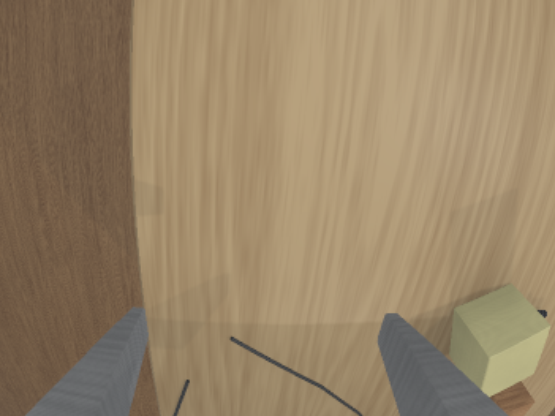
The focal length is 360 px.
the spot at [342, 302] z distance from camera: 23.4 cm.
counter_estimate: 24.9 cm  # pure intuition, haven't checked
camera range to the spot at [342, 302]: 23.4 cm.
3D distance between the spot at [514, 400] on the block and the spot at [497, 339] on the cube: 15.6 cm.
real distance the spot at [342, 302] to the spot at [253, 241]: 7.7 cm.
